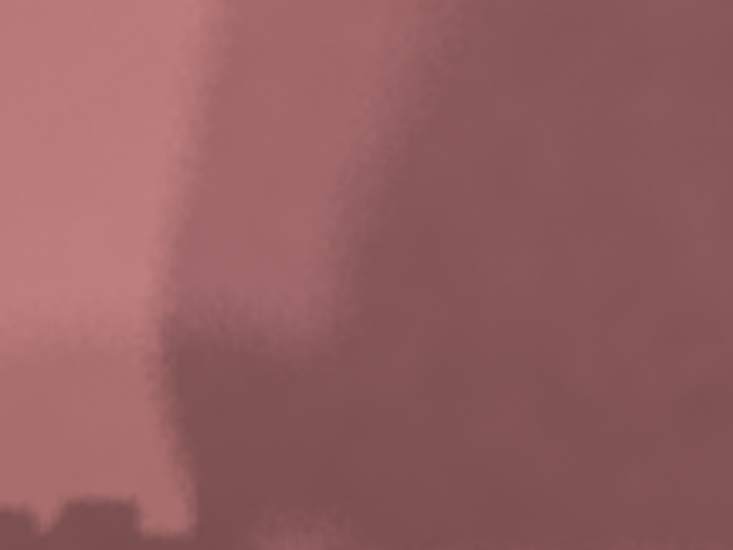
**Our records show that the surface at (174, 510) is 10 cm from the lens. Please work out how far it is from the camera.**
10 cm

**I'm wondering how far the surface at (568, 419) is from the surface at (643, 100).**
roughly 2.6 cm

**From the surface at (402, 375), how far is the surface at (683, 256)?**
roughly 2.4 cm

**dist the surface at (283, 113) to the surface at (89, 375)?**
roughly 2.6 cm

